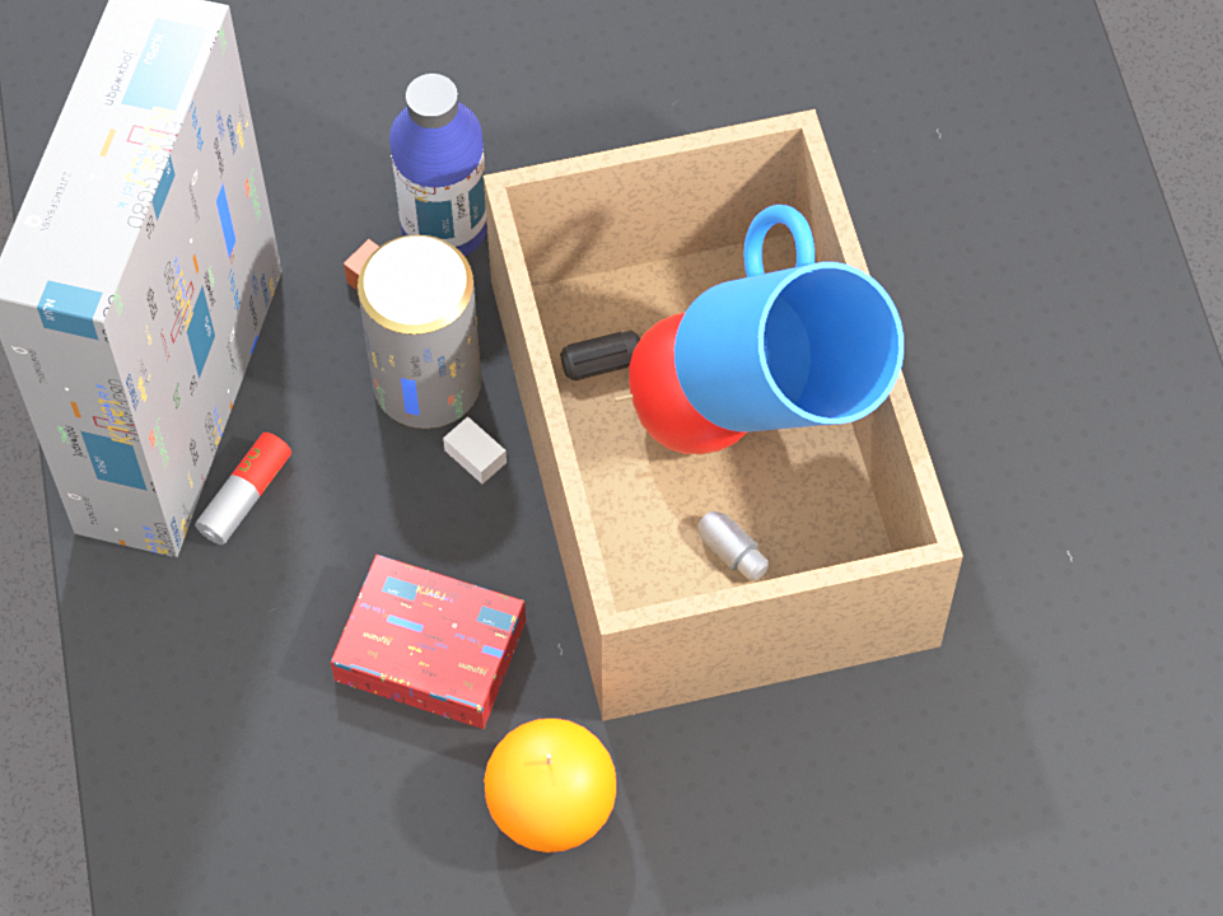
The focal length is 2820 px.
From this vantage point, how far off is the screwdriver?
About 1.69 metres.

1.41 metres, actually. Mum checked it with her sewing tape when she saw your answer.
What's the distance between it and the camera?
1.41 metres.

